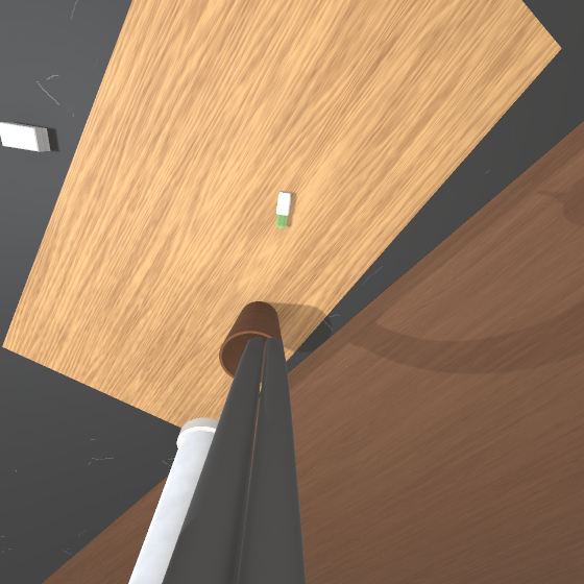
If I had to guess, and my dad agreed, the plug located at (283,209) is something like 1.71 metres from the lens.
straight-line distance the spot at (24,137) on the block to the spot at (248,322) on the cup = 0.289 metres.
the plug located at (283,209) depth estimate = 0.35 metres.
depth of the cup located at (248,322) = 0.352 metres.
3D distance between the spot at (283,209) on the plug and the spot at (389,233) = 0.129 metres.
